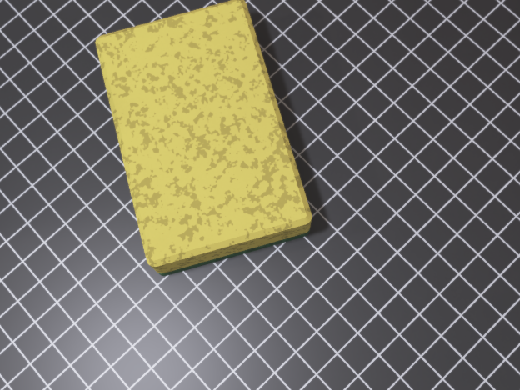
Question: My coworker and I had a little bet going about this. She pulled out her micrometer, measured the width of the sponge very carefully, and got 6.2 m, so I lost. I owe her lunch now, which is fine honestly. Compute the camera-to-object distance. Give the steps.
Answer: 6.2 m can't be right, so I'll go by the picture.
True span ≈ 6.2 cm
Opposite edges: (123, 158), (280, 114)
Span in pixels = √((280 - 123)² + (158 - 114)²) = 163 px
Focal length ≈ 770 px
Distance = focal length × true span / span in pixels = 770 × 6.2 / 163 = 29.3 cm
